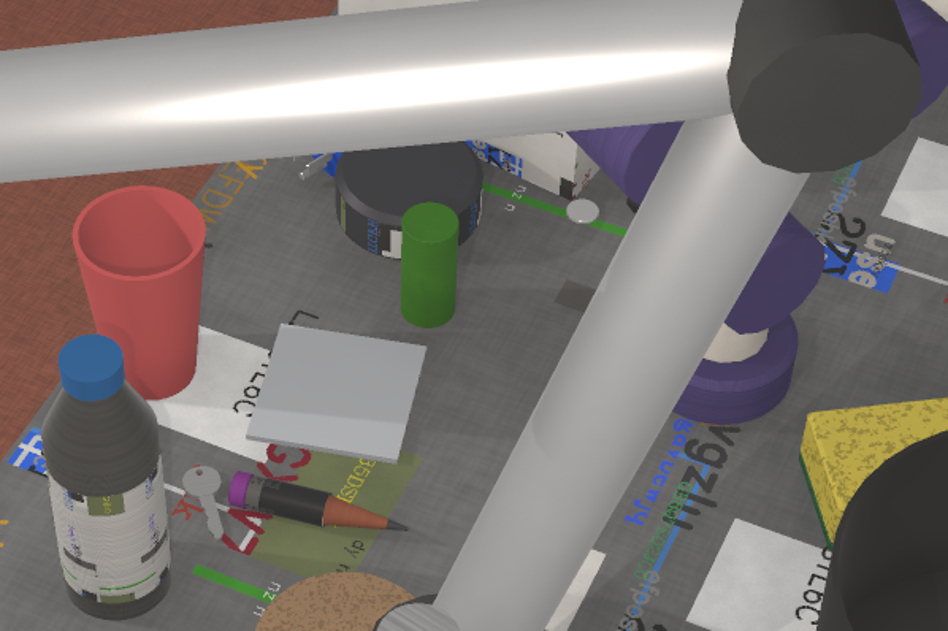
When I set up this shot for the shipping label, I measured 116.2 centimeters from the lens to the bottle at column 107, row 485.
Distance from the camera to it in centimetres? 116.2 centimeters.
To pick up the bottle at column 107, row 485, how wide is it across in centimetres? 5.5 centimeters.
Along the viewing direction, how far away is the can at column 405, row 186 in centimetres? 139.7 centimeters.
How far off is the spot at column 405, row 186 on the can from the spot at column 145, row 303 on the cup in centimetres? 20.2 centimeters.
